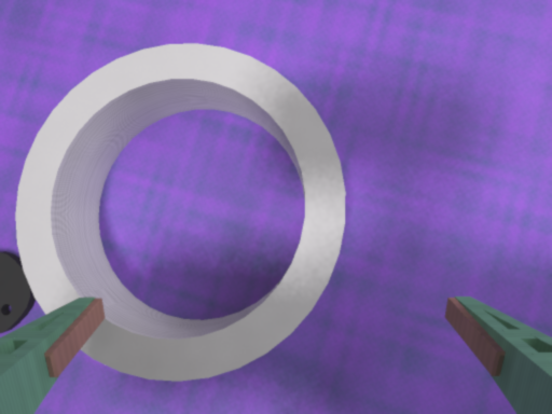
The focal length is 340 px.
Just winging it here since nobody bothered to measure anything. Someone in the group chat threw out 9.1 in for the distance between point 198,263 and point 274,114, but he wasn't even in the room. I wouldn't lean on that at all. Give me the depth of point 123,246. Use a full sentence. The z-distance from the camera to point 123,246 is 4.9 in.
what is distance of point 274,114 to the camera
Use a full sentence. In camera coordinates, point 274,114 has a depth of 3.9 in.
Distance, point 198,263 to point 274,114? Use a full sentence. The straight-line distance between point 198,263 and point 274,114 is 2.3 in.
